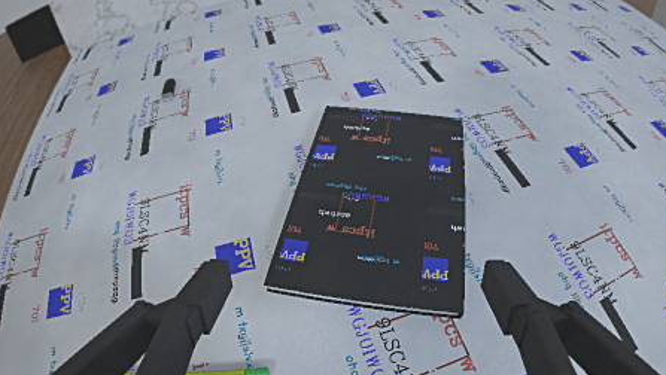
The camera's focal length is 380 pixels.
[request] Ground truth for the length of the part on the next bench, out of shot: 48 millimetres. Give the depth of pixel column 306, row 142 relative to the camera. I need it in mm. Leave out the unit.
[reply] 343
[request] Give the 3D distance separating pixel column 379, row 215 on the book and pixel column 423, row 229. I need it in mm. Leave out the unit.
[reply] 34
